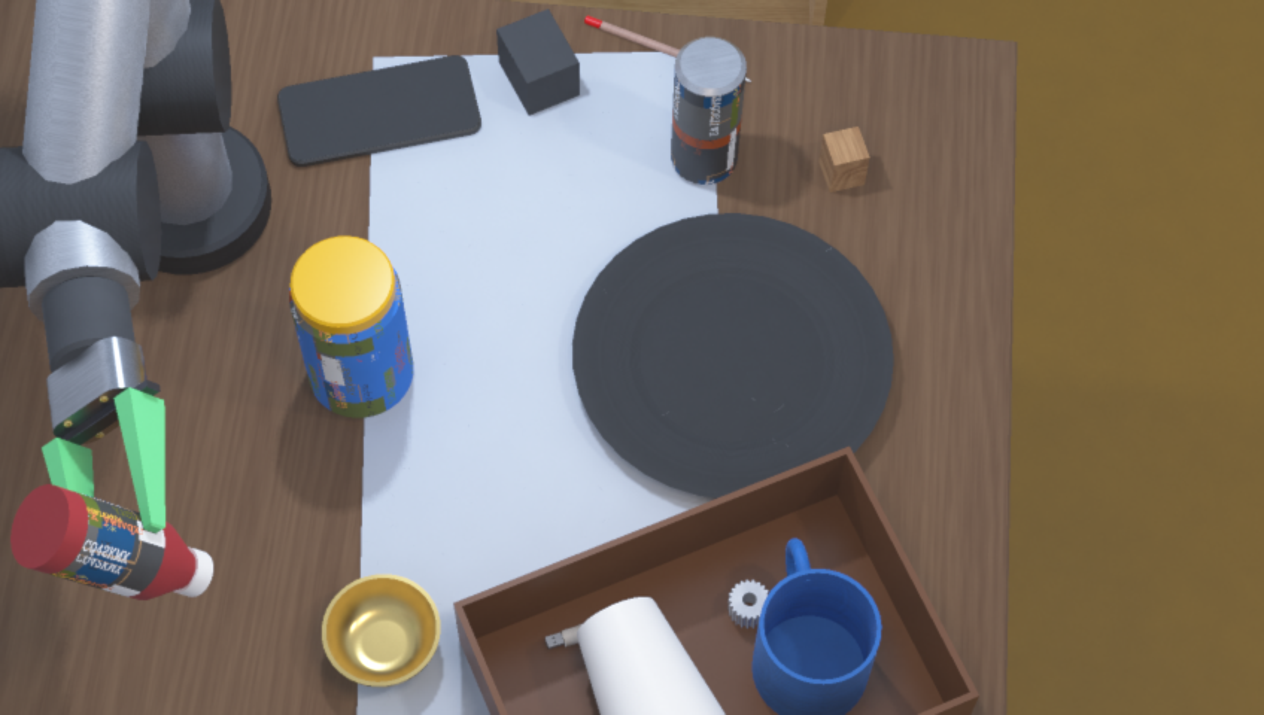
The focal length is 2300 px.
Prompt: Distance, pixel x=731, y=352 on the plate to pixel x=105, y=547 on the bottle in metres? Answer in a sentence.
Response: I get 0.54 meters.

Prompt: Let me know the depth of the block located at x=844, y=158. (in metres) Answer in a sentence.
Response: The block located at x=844, y=158 sits about 1.77 meters away.

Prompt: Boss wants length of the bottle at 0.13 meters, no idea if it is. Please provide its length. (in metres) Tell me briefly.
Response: Around 0.14 meters long.

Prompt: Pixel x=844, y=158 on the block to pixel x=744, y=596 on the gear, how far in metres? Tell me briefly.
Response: approx 0.36 meters

